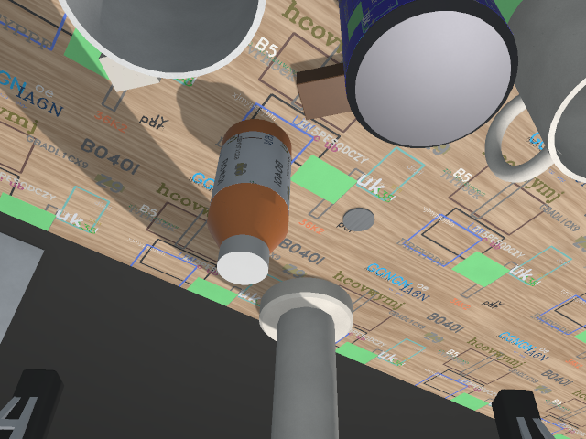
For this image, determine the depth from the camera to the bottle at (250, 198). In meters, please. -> 0.33 metres.
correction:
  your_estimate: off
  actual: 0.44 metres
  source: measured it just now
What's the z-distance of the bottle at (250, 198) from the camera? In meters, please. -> 0.44 metres.
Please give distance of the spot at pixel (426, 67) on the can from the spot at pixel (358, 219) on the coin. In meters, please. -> 0.3 metres.
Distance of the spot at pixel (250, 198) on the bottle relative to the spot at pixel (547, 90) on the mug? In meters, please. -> 0.23 metres.
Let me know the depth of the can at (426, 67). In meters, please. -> 0.31 metres.
